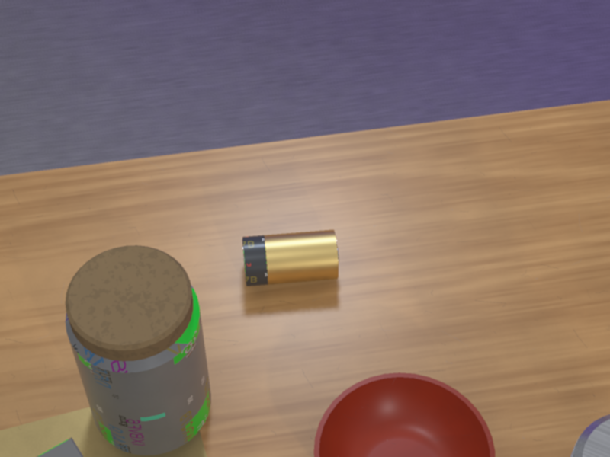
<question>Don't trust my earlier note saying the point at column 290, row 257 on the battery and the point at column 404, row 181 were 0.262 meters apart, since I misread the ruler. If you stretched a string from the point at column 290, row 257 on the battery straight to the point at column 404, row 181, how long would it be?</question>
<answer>That's roughly 0.123 meters.</answer>
